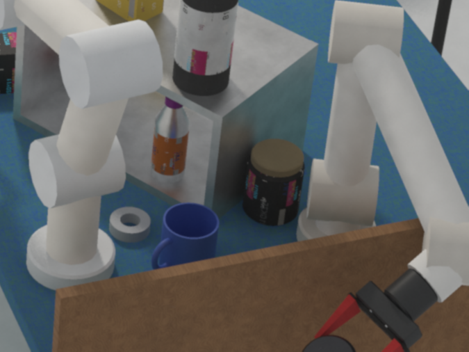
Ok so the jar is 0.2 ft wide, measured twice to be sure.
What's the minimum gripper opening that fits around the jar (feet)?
0.2
